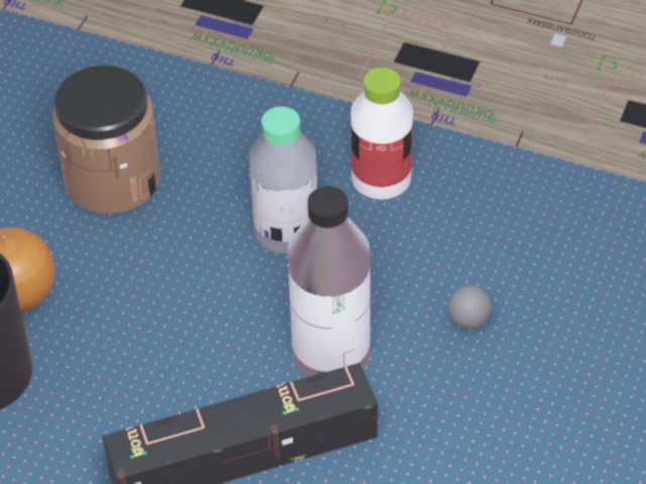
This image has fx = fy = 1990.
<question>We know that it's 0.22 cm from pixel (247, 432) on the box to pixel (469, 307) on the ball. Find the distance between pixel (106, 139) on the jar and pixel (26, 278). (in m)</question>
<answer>approximately 0.13 m</answer>
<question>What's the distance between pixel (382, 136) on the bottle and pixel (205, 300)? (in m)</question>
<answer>approximately 0.2 m</answer>
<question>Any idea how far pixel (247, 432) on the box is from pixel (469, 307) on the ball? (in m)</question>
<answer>About 0.22 m, going by the photo. Is 0.22 cm a typo?</answer>
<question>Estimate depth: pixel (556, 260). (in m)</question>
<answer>approximately 1.65 m</answer>
